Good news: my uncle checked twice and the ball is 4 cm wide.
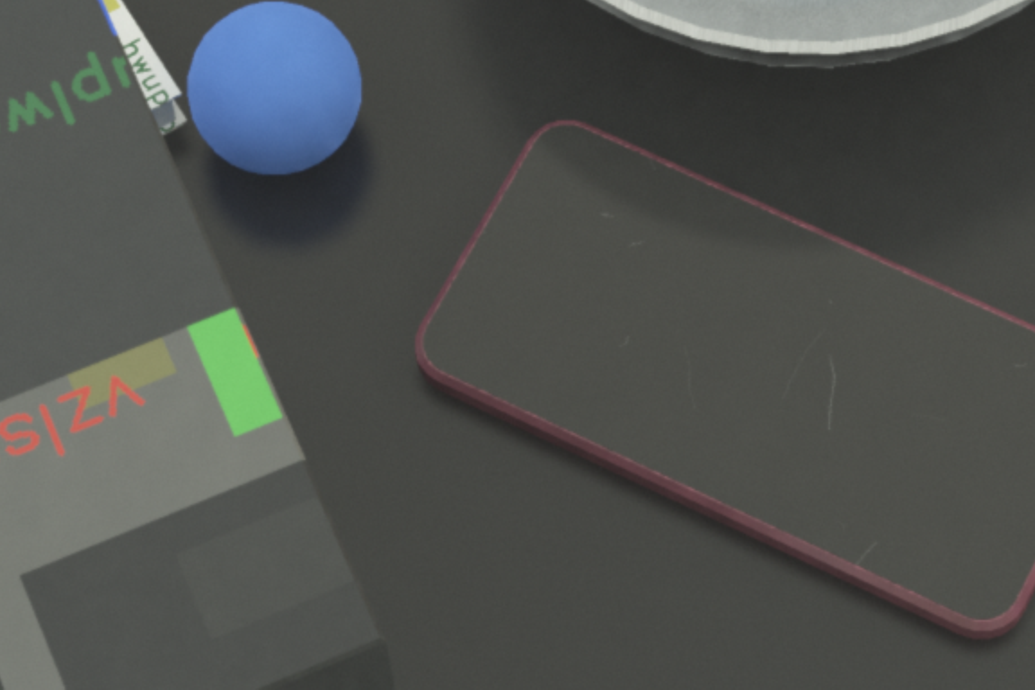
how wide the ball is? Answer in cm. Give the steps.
Physical size = 4.0 cm (as stated)
Answer: 4.0 cm
